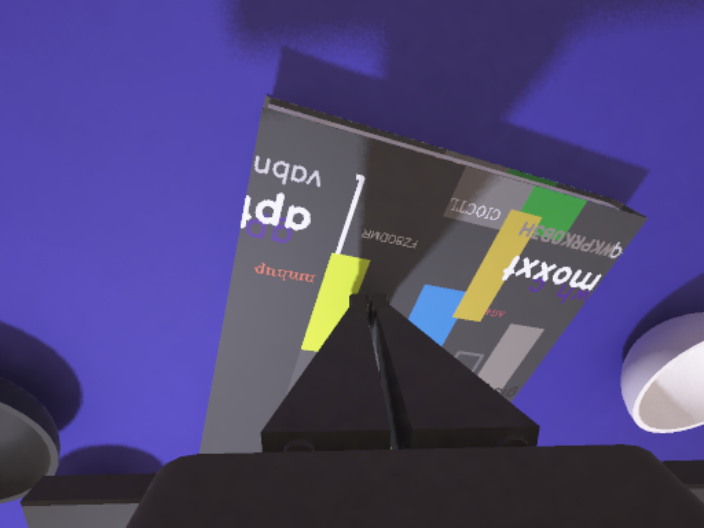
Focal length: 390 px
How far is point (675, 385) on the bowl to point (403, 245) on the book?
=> approximately 216 millimetres
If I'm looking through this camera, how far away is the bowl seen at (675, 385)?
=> approximately 236 millimetres
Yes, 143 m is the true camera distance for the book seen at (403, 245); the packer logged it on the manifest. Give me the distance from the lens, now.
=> About 143 millimetres, going by the photo. Is 143 m a typo?
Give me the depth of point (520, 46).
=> approximately 131 millimetres
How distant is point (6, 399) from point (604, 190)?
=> approximately 259 millimetres
